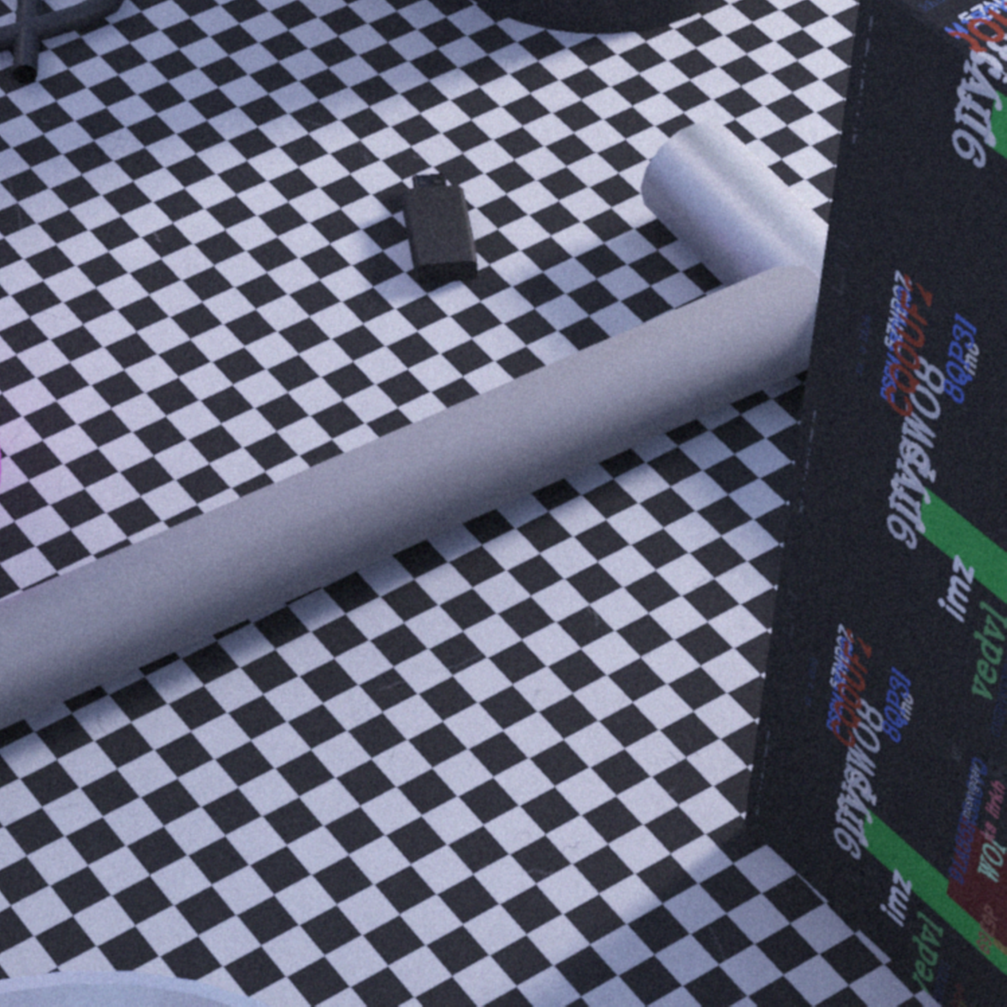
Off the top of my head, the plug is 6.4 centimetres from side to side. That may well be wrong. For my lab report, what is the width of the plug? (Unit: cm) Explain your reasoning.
Distance ~ 84.4 cm
Endpoints: (408, 234), (470, 222)
Span in pixels = sqrt((470 - 408)**2 + (234 - 222)**2) = 63 px
Focal length ~ 3550 px
True span = distance * span in pixels / focal length = 84.4 * 63 / 3550 = 1.5 cm
